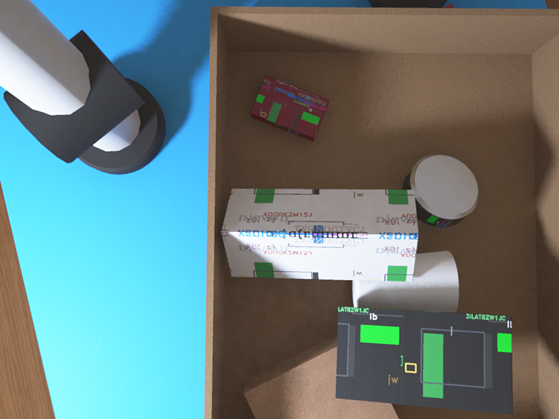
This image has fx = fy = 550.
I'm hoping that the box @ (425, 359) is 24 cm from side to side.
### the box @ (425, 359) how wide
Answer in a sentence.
Edge to edge, the box @ (425, 359) spans 9.4 cm.

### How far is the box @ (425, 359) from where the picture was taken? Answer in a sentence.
Along the camera's viewing axis, the box @ (425, 359) is 56.1 cm out.

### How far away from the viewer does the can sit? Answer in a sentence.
The distance between the lens and the can is 64 cm.

